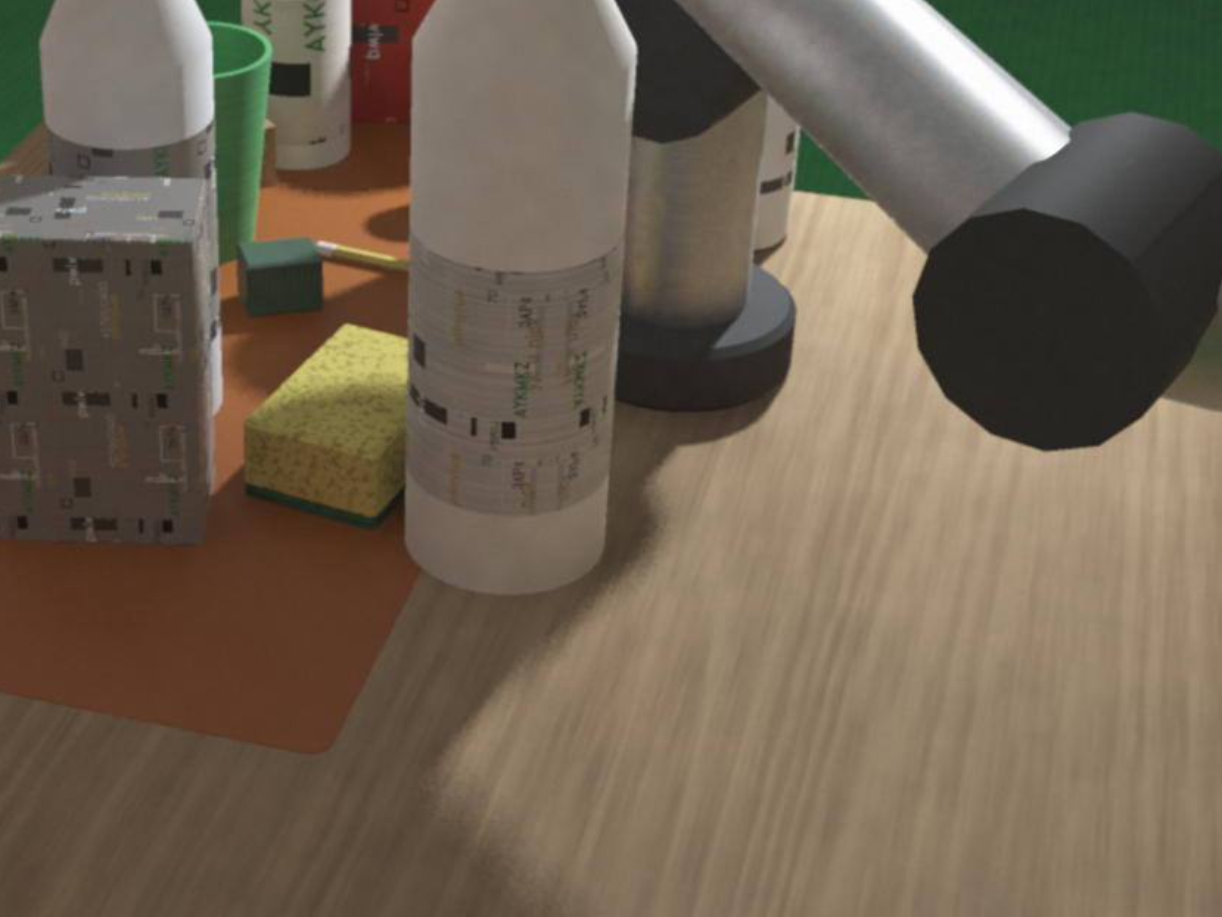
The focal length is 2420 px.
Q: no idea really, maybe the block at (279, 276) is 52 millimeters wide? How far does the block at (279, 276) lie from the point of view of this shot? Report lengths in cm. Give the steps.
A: Actual size ~ 4.3 cm
Opposite edges: (238, 281), (321, 272)
Apparent size = sqrt((321 - 238)**2 + (281 - 272)**2) = 83 px
Depth = focal length * actual size / apparent size = 2420 * 4.3 / 83 = 125.4 cm
